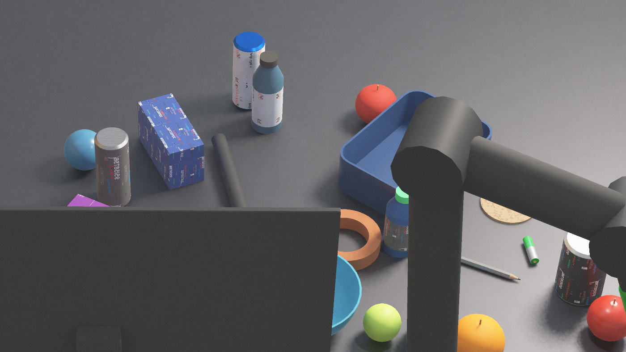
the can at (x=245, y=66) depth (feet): 9.4
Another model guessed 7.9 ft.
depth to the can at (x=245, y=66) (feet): 9.4
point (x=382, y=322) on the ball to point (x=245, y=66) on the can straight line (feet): 1.9
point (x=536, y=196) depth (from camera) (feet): 6.2
